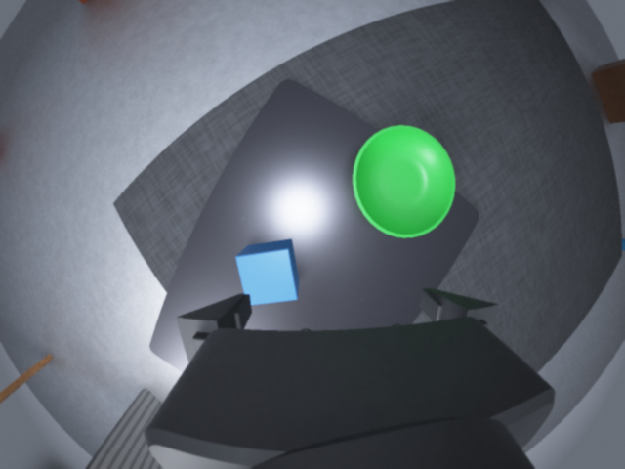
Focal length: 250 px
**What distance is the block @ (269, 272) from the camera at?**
22.3 centimetres.

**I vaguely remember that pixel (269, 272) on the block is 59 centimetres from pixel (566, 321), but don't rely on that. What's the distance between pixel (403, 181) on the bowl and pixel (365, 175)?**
4.6 centimetres.

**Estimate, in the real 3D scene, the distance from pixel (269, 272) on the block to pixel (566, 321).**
63.8 centimetres.

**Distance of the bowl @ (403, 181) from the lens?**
25.7 centimetres.

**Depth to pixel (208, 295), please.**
28 centimetres.

